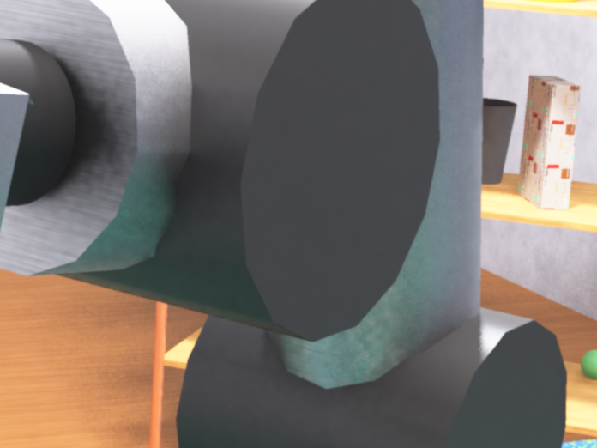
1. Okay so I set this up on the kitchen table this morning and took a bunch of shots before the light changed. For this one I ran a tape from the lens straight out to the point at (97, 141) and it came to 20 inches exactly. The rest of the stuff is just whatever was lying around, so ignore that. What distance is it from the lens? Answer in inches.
20 inches
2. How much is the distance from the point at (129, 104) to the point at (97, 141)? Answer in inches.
0.7 inches
